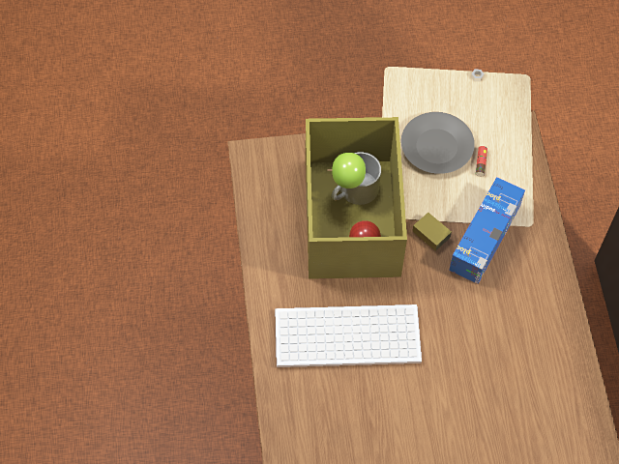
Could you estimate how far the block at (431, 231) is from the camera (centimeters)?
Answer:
268 cm.
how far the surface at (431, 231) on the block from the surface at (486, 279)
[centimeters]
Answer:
~16 cm
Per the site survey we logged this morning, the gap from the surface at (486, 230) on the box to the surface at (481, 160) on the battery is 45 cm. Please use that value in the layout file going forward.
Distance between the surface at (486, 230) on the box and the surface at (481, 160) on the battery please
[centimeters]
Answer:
The stated value is 45 cm.
